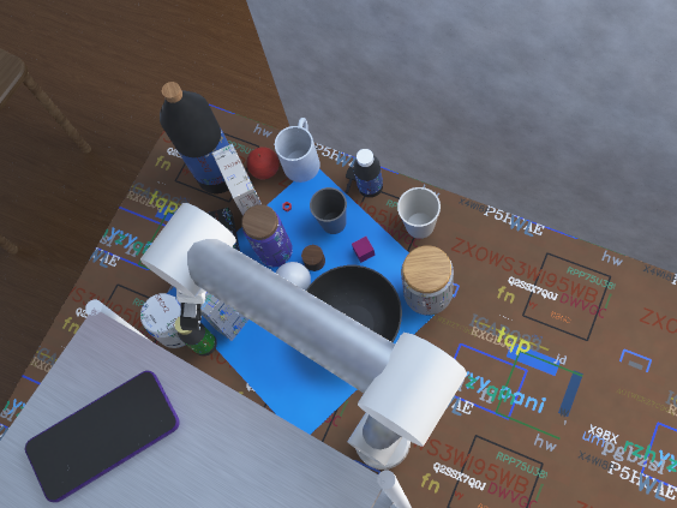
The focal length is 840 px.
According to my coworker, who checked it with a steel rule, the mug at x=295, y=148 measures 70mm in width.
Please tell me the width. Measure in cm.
7cm
